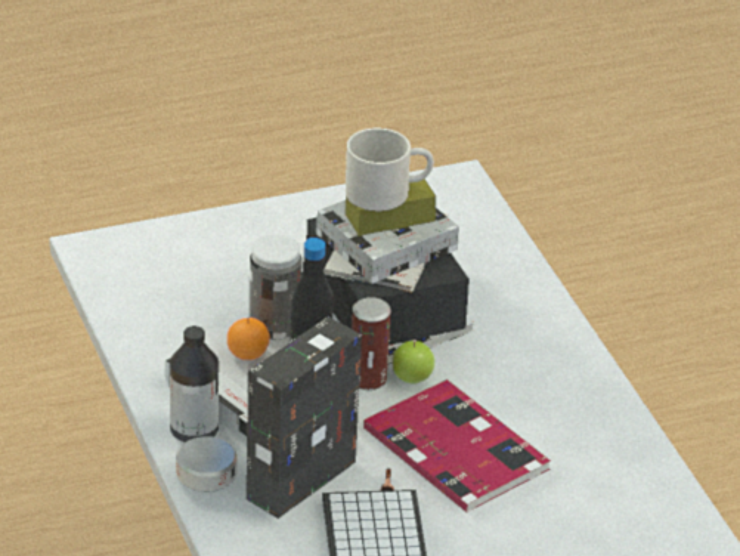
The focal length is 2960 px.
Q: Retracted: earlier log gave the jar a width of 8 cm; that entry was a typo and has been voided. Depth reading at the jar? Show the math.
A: Actual span: about 6.5 cm
Endpoints: (250, 286), (294, 287)
Span in pixels = sqrt((294 - 250)^2 + (287 - 286)^2) = 44 px
Distance = focal length * actual span / span in pixels = 2960 * 6.5 / 44 = 437.3 cm
